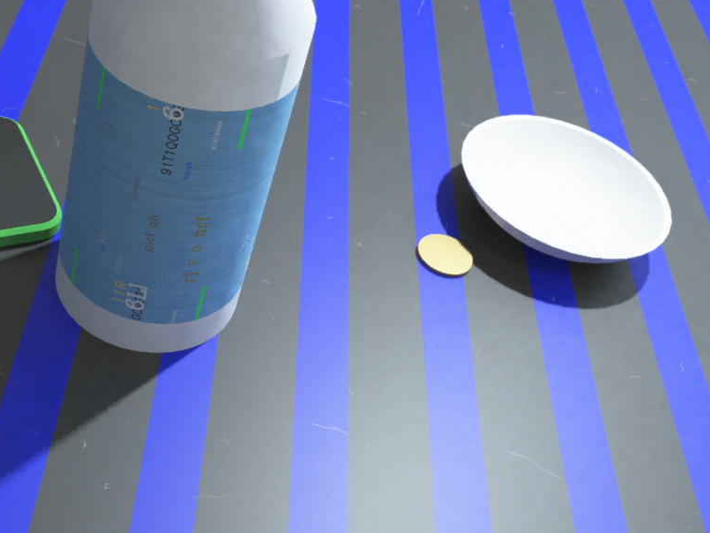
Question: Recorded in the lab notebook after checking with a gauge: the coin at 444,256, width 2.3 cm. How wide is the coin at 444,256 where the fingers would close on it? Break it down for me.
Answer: Physical size = 2.3 cm (as stated)
So the width is 2.3 cm.
